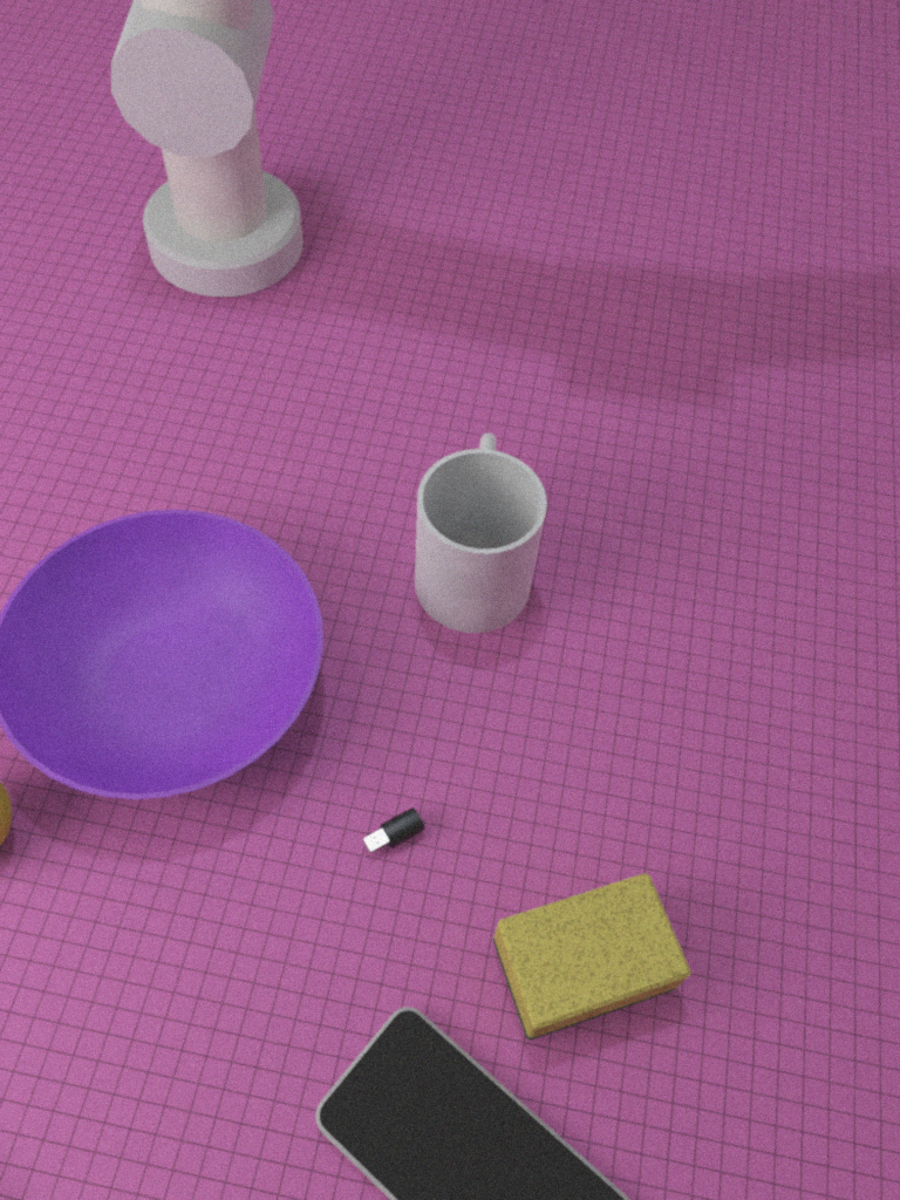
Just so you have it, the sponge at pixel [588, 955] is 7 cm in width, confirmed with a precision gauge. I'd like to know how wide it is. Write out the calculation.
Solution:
Actual size = 7.0 cm (given)
There's nothing to calculate: the width is 7.0 cm.
